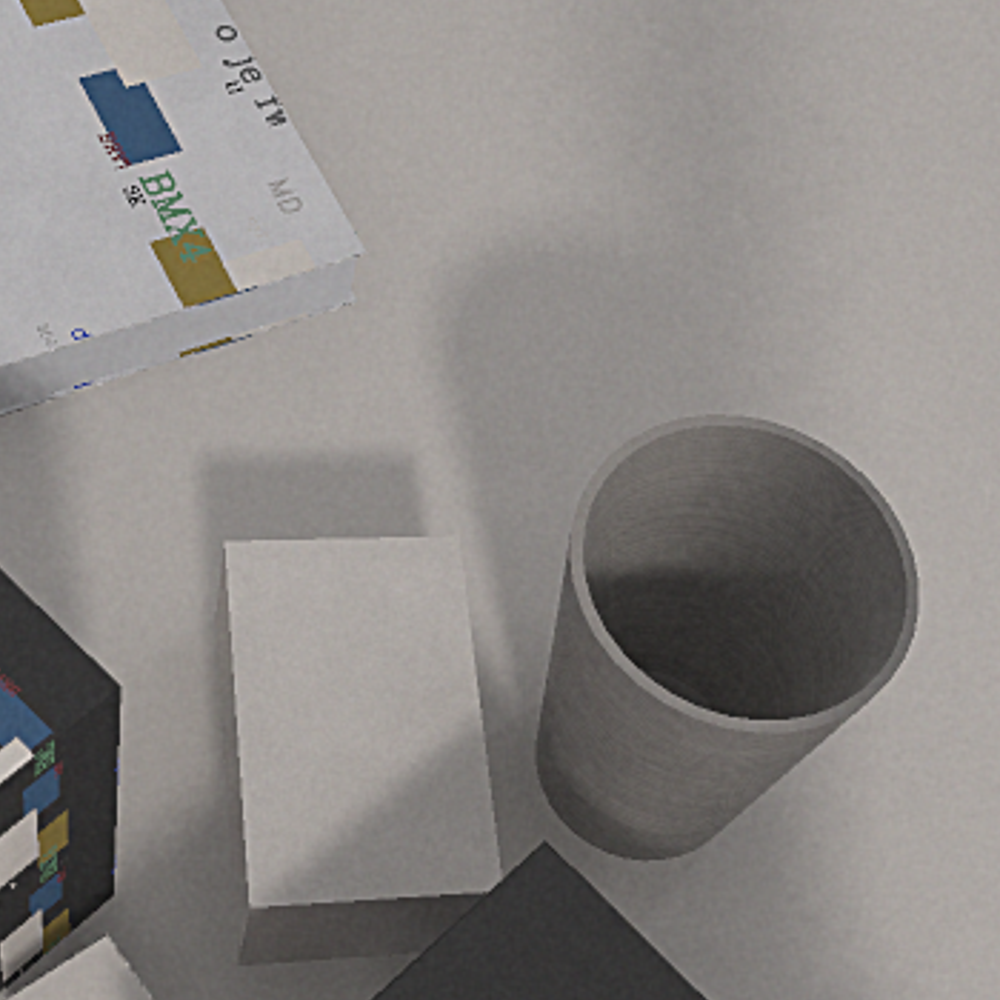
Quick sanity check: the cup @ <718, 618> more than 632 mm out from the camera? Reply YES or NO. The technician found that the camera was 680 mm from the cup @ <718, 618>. YES
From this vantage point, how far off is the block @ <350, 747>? 623 mm
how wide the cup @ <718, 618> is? 93 mm
